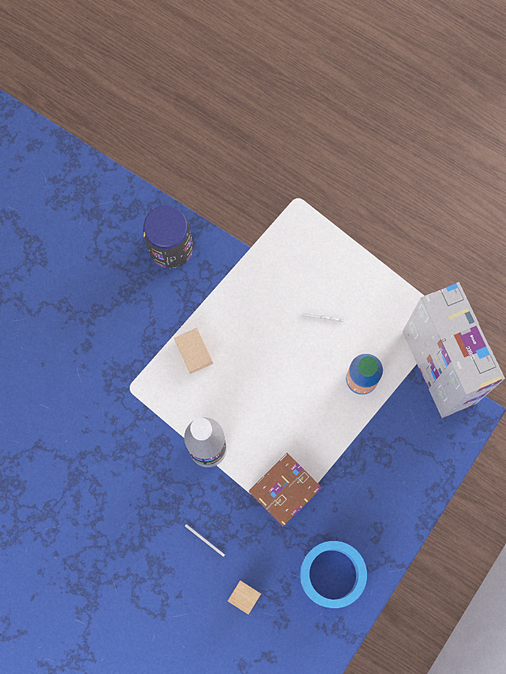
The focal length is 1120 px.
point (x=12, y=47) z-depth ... 8.8 feet.
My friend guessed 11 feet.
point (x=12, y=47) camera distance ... 8.8 feet.
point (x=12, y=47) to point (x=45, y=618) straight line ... 4.9 feet.
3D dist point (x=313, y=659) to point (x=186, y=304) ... 2 feet.
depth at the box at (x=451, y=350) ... 5.3 feet.
